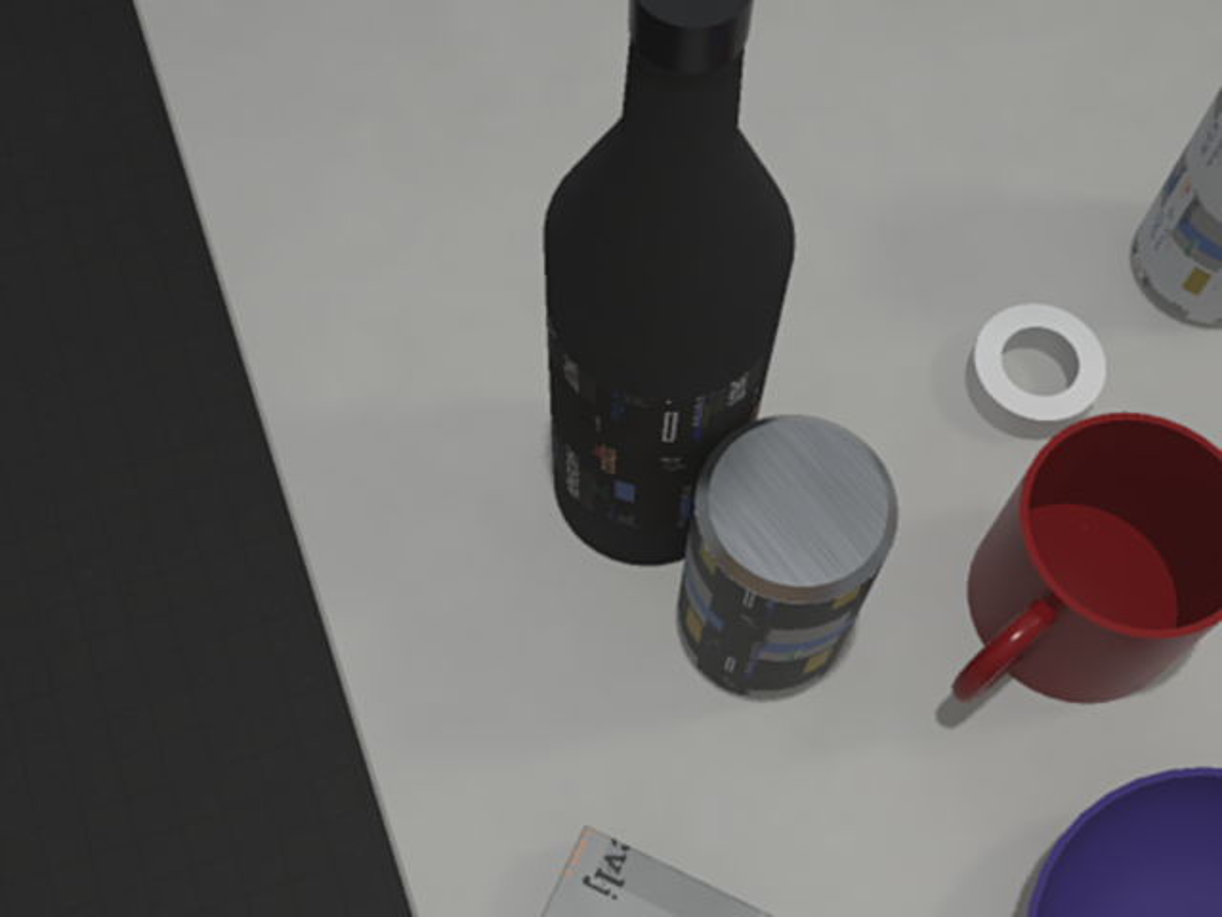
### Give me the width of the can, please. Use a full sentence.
For the can, the width is 6 centimetres.

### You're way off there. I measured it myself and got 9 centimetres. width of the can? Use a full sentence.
Measured across, the can comes to 9 centimetres.

